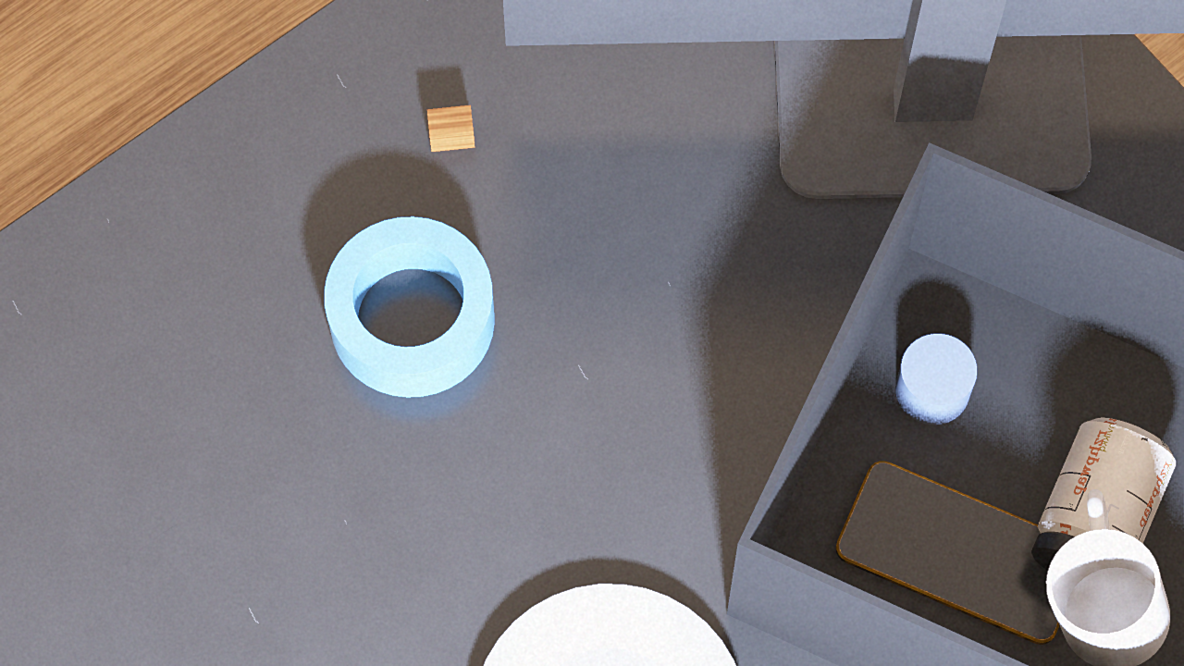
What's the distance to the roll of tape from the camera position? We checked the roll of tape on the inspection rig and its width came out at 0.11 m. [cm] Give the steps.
Actual span = 11.0 cm (given)
Endpoints: (329, 324), (491, 289)
Apparent span = √((491 − 329)² + (324 − 289)²) = 166 px
Focal length ≈ 3060 px
Distance = focal length × actual span / apparent span = 3060 × 11.0 / 166 = 202.8 cm
